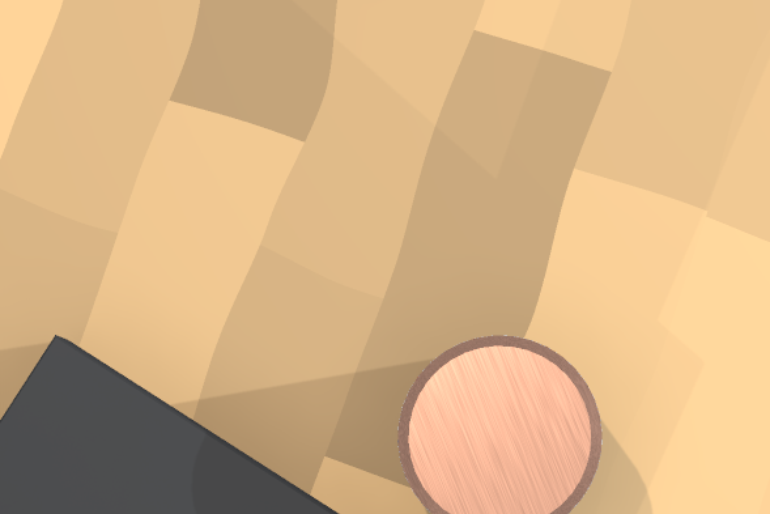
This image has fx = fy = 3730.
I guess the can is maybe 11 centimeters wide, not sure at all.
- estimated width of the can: 7 centimeters.
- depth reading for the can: 135 centimeters.
